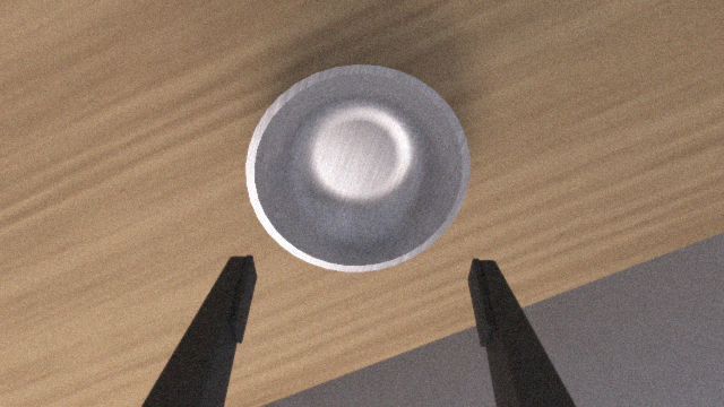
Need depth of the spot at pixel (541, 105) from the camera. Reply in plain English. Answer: It's roughly 7.9 inches from the lens.
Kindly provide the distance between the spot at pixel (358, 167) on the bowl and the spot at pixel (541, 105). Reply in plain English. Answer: About 3.2 inches.
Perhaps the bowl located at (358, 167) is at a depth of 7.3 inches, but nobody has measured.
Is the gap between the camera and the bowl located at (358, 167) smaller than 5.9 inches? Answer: no
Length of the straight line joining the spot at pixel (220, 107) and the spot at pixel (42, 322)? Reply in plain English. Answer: They're about 5.6 inches apart.
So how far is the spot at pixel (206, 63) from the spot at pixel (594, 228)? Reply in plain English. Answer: Around 7.5 inches.
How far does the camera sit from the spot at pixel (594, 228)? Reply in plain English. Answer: It's 9 inches away.
